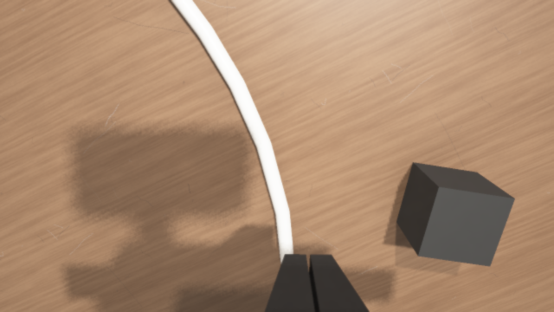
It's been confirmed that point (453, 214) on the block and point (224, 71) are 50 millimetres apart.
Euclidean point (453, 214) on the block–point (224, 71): 50 millimetres
